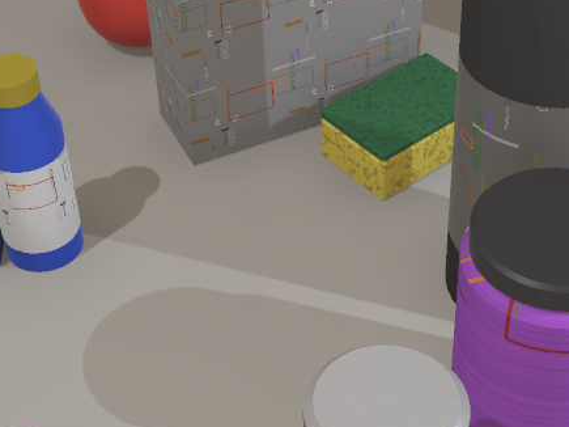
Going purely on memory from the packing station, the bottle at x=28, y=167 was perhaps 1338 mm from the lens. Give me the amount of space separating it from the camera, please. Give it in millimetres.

about 705 mm

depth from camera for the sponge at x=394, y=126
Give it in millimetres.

about 784 mm

